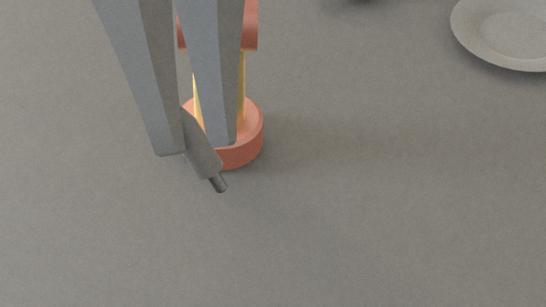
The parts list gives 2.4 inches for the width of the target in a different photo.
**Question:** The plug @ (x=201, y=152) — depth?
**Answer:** 15.7 inches

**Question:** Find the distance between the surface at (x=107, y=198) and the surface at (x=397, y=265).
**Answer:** 10.4 inches

